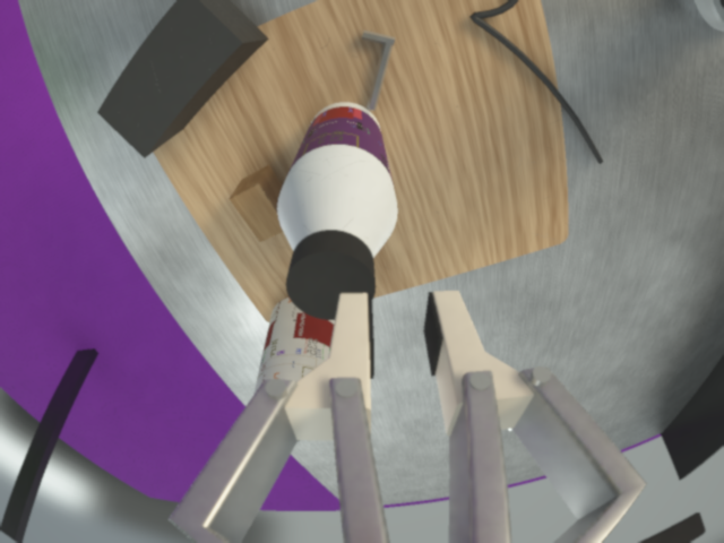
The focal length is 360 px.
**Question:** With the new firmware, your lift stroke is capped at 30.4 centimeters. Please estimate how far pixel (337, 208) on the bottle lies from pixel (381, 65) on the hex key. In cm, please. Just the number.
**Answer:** 14.3

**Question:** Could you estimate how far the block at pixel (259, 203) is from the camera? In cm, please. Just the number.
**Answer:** 24.2

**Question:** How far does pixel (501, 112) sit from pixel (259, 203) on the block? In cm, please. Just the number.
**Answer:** 18.9

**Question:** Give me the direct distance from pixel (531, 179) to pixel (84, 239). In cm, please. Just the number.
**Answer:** 178.5

